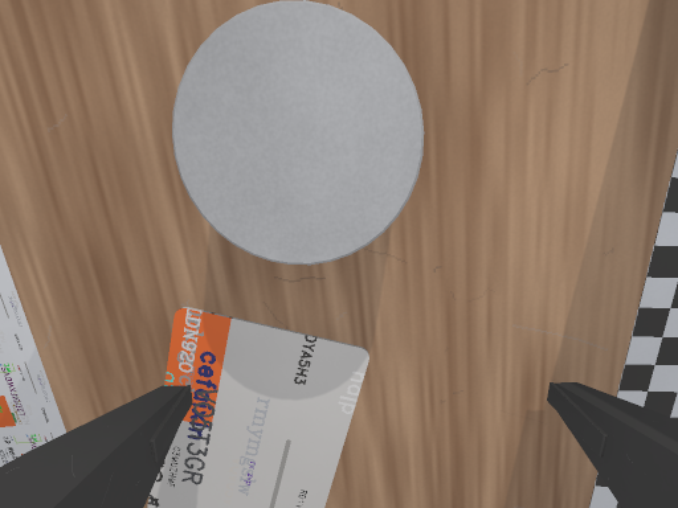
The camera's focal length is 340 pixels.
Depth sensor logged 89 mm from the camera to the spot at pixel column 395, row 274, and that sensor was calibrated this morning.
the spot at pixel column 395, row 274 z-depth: 89 mm
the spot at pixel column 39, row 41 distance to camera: 77 mm
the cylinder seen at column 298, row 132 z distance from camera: 60 mm
